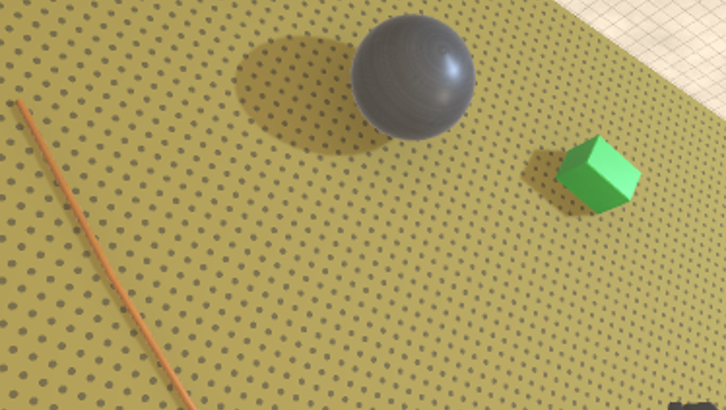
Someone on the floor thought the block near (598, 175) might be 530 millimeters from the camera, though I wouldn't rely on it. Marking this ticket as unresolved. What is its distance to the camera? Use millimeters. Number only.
473
